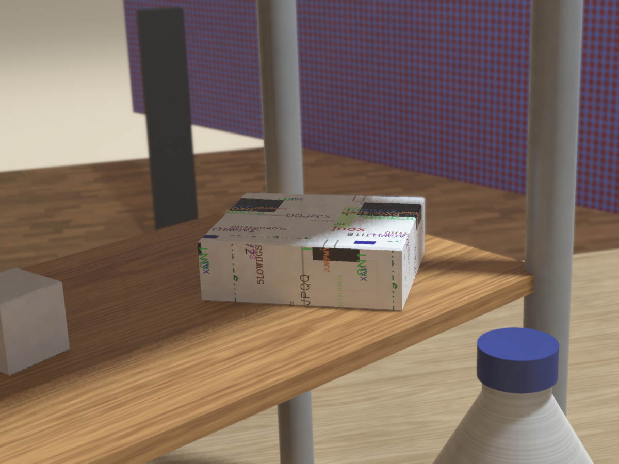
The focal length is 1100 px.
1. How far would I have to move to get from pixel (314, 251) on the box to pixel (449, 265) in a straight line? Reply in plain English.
The 3D distance between pixel (314, 251) on the box and pixel (449, 265) comes to 0.081 m.
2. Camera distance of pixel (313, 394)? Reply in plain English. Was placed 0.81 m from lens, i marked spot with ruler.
Pixel (313, 394) is at a depth of 0.81 m.
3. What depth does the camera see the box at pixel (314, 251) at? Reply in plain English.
Seen from the camera, the box at pixel (314, 251) lies at a depth of 0.461 m.
